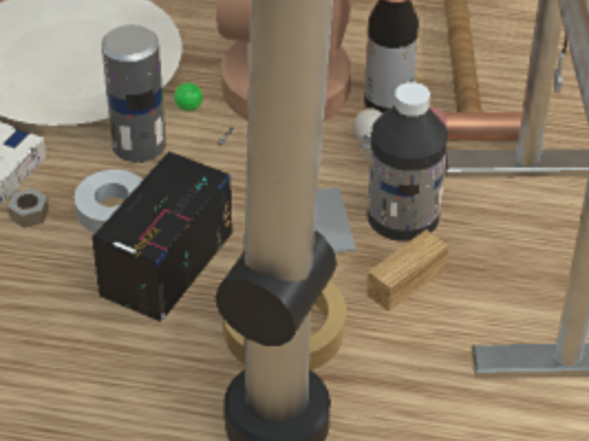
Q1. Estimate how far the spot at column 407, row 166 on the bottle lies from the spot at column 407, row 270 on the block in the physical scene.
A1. 9.1 cm.

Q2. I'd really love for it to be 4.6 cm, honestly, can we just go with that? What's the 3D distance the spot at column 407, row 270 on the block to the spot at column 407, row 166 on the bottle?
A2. 9.1 cm.

